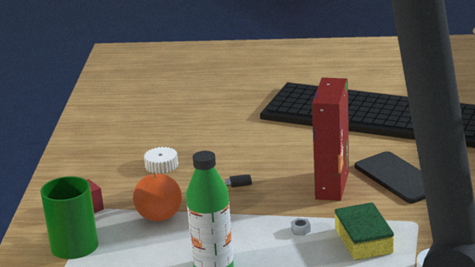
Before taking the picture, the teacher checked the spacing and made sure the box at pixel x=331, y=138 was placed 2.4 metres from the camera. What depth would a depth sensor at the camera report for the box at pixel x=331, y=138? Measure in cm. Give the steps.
Distance from the camera ≈ 240.0 cm (from the question)
There's nothing to calculate: the depth is 240.0 cm.
